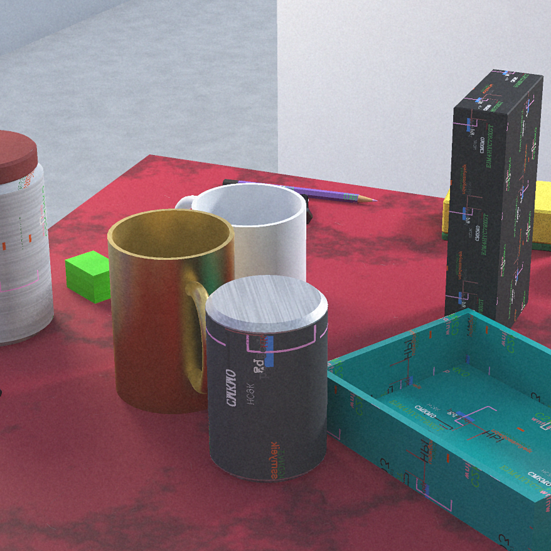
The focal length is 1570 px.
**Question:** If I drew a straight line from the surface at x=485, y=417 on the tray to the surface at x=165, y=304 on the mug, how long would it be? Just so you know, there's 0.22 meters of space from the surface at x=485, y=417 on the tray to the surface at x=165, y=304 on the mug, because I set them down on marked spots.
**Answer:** 0.22 meters

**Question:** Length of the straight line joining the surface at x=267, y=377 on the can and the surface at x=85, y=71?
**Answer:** Roughly 3.897 meters

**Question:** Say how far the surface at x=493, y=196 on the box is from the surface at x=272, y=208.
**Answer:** Roughly 0.202 meters

